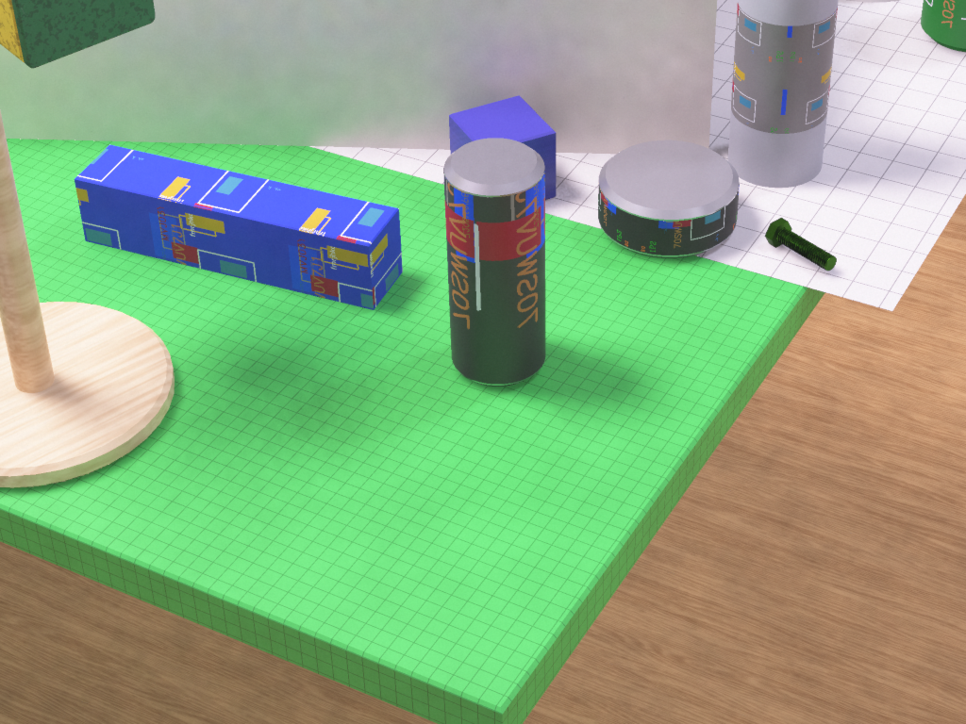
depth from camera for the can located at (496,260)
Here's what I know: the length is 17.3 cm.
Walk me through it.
Actual size = 17.3 cm (given)
Edges: (494, 138), (495, 386)
Size in the image = √((495 - 494)² + (386 - 138)²) = 248 px
Focal length ≈ 2000 px
Depth = focal length · actual size / size in the image = 2000 · 17.3 / 248 = 139.5 cm
